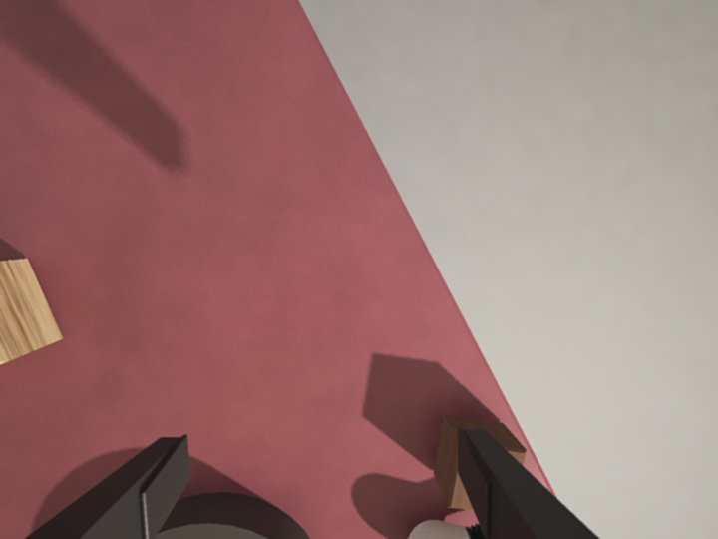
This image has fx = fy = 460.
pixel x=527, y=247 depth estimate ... 87.7 cm
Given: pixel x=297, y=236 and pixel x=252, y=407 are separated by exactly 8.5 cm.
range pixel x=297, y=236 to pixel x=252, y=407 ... 8.5 cm
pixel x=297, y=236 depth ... 21.7 cm
